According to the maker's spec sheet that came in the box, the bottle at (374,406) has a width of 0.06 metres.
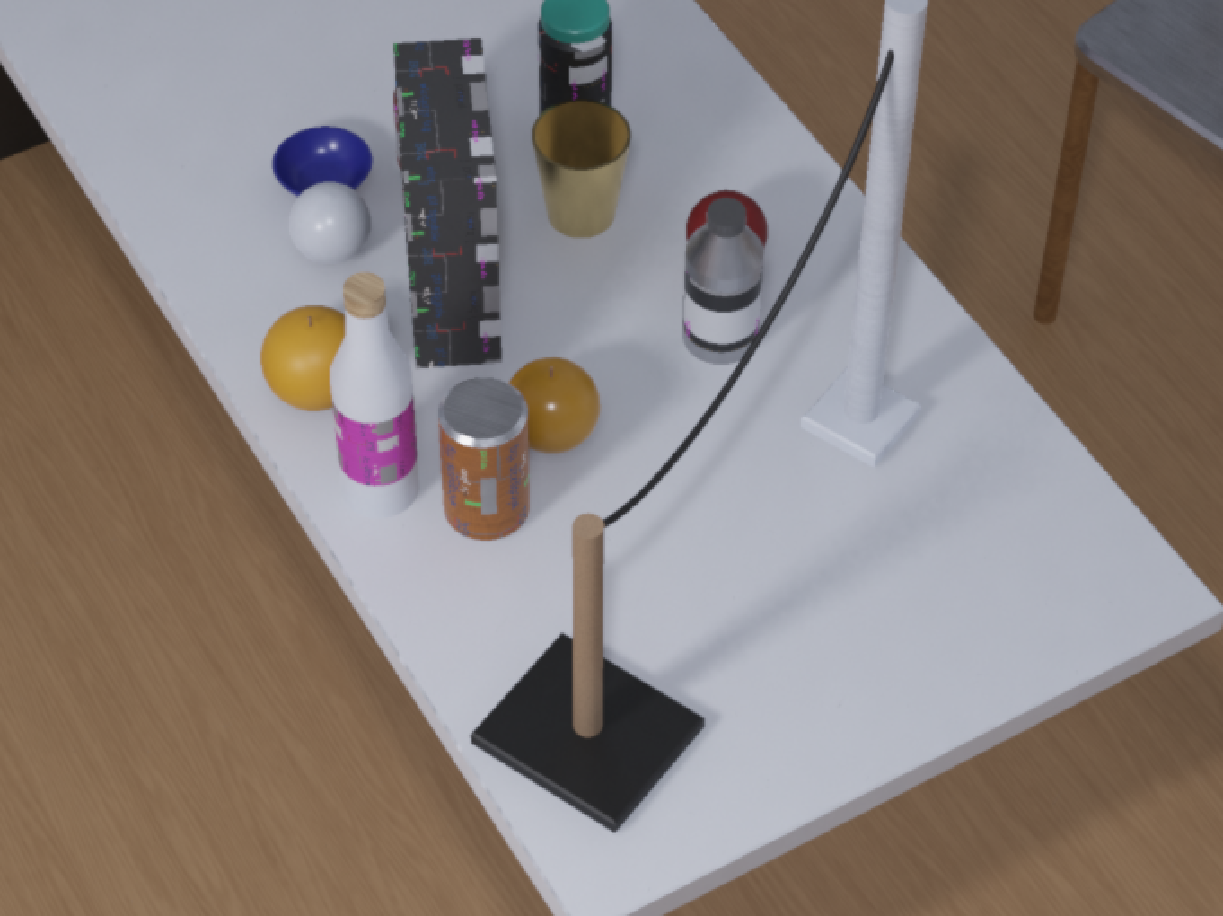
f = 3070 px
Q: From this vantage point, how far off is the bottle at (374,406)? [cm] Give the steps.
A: Real span: about 6.0 cm (from the question)
Opposite edges: (333, 397), (412, 392)
Span in the image = sqrt((412 - 333)^2 + (397 - 392)^2) = 79 px
Depth = focal length * real span / span in the image = 3070 * 6.0 / 79 = 233.2 cm
